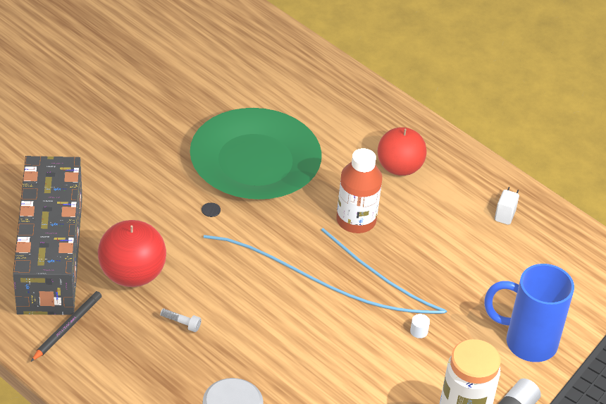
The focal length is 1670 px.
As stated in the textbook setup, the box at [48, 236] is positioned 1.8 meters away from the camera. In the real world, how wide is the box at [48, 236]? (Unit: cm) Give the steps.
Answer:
Depth: about 180.0 cm, as given
Edges: (17, 233), (79, 238)
Span in pixels = sqrt((79 - 17)^2 + (238 - 233)^2) = 62 px
True span = depth * span in pixels / focal length = 180.0 * 62 / 1670 = 6.7 cm
